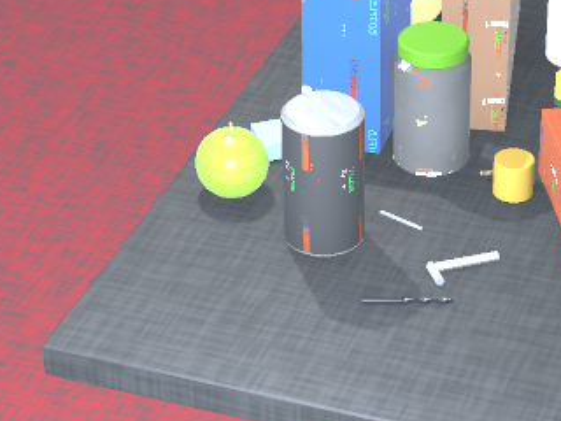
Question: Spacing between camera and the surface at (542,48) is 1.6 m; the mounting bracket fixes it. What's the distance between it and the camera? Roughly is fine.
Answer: Based on your figure, 1.6 m.

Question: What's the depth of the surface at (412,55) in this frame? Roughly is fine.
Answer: 1.4 m from the camera.

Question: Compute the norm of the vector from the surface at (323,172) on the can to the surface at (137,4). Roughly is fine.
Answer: 1.5 m

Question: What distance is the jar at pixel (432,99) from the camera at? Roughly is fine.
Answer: The depth is 1.4 m.

